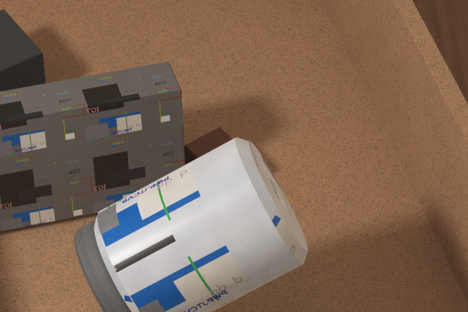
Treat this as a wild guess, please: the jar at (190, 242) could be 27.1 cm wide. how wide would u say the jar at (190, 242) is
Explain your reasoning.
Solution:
Distance: about 104.7 cm
Opposite edges: (155, 181), (222, 306)
Apparent size = sqrt((222 - 155)^2 + (306 - 181)^2) = 142 px
Focal length: about 1700 px
True size = distance * apparent size / focal length = 104.7 * 142 / 1700 = 8.7 cm
